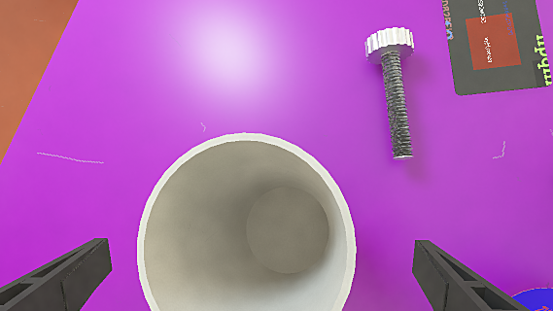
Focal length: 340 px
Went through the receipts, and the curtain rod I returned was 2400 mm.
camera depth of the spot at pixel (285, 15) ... 242 mm.
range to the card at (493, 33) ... 207 mm.
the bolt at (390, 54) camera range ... 201 mm.
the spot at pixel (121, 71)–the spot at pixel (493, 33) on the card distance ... 265 mm.
